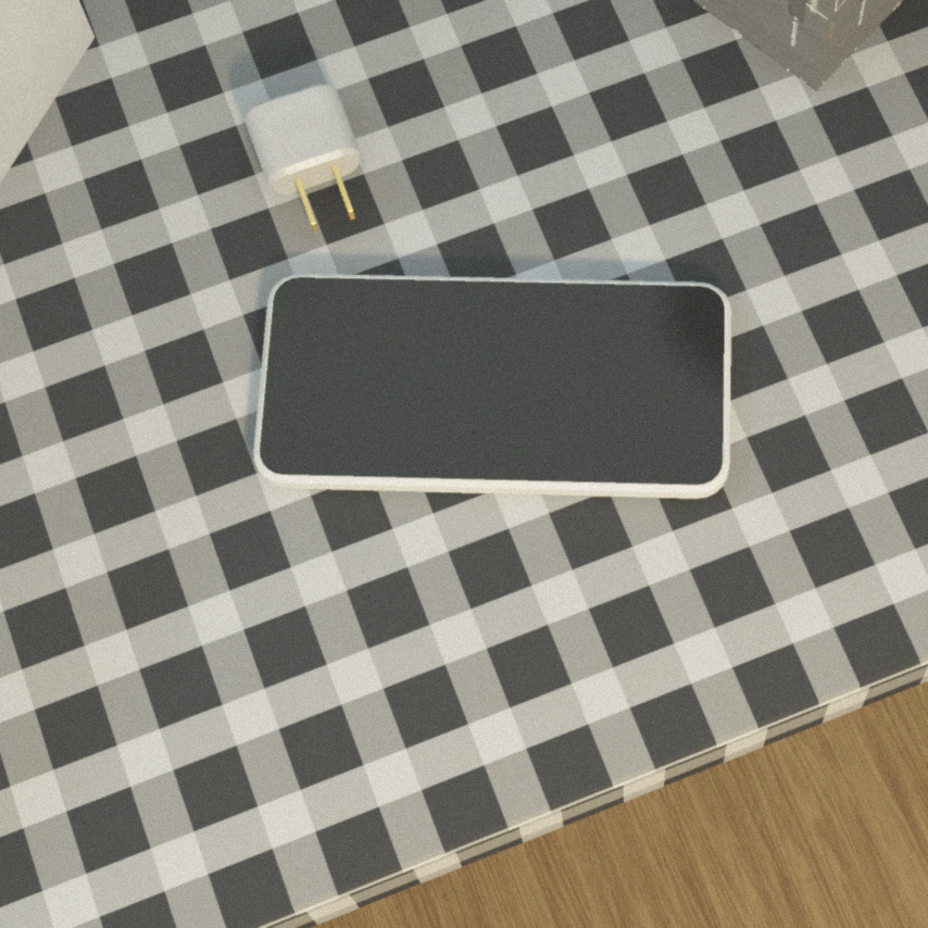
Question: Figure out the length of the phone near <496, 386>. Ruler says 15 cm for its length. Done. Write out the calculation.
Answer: Physical span = 15.0 cm (your figure)
No estimate is needed, so the answer is 15.0 cm.
